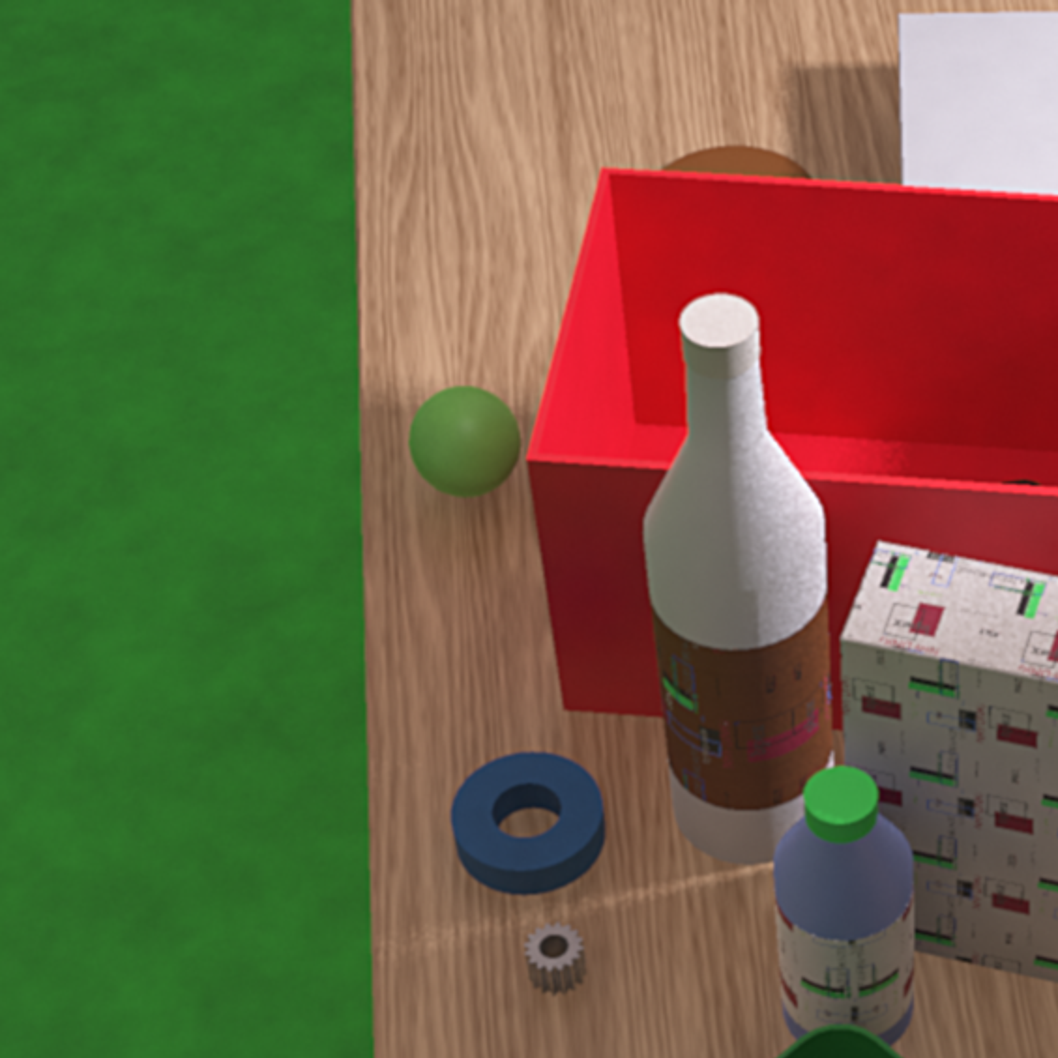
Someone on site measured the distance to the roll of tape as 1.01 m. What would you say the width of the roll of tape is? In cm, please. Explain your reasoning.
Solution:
Distance: about 101.0 cm, as given
Edge pixels: (454, 834), (603, 813)
Size in pixels = sqrt((603 - 454)^2 + (834 - 813)^2) = 150 px
Focal length: about 2930 px
Physical size = distance * size in pixels / focal length = 101.0 * 150 / 2930 = 5.2 cm
